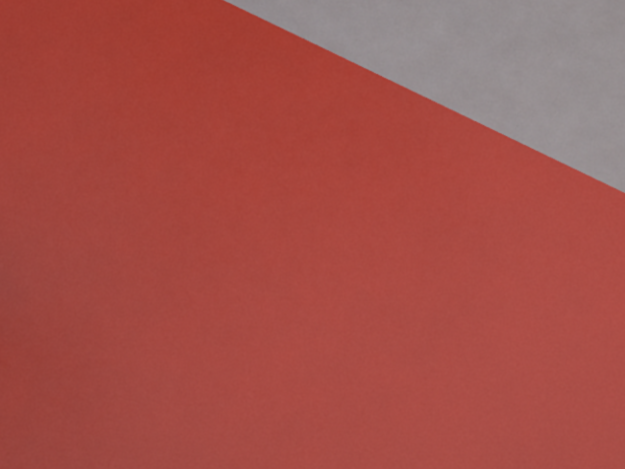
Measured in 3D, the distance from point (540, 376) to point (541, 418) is 2.5 cm.
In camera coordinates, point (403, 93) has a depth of 65.9 cm.
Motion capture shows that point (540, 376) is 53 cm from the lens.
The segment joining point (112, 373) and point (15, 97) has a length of 23.2 cm.
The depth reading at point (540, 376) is 53 cm.
